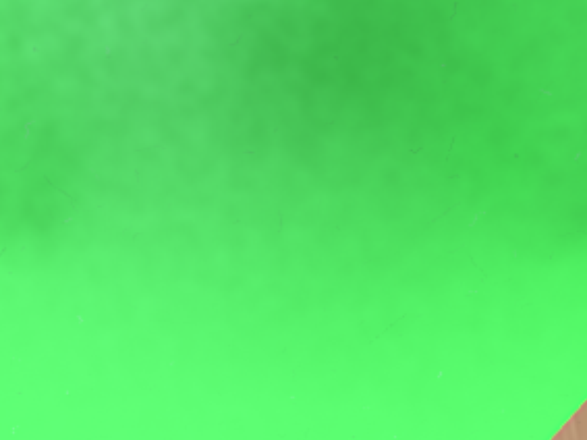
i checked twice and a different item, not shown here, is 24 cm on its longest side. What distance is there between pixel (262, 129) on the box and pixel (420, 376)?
They're about 6 cm apart.
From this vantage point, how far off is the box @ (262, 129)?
That's 10 cm.
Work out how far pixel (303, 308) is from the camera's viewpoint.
12 cm, roughly.
